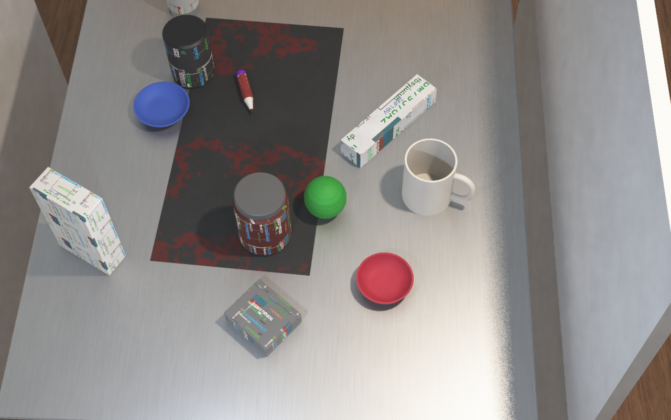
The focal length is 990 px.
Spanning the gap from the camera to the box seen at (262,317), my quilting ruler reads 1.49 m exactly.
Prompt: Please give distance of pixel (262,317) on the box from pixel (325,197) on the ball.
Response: 0.21 m

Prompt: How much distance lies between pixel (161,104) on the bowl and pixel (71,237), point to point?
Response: It comes to 0.32 m.

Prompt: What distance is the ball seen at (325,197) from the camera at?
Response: The camera is 1.56 m from the ball seen at (325,197).

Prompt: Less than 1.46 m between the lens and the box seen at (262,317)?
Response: No.

